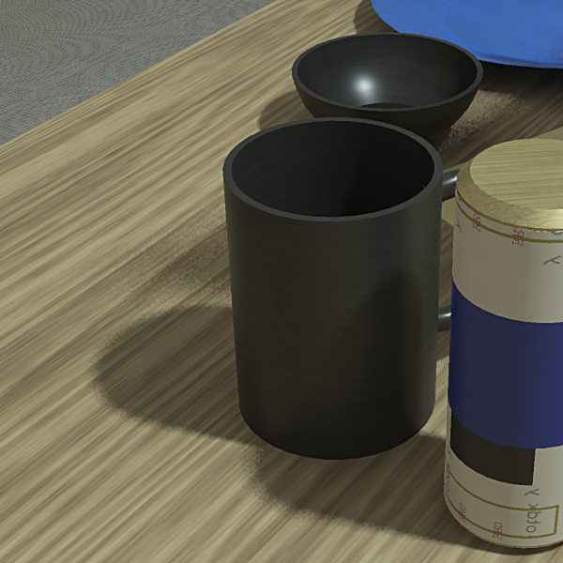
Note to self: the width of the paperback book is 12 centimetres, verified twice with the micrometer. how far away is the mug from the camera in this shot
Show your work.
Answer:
True span: about 7.5 cm
Edges: (231, 288), (438, 288)
Apparent span = 438 - 231 = 207 px
Focal length: about 1330 px
Depth = focal length * true span / apparent span = 1330 * 7.5 / 207 = 48.2 cm
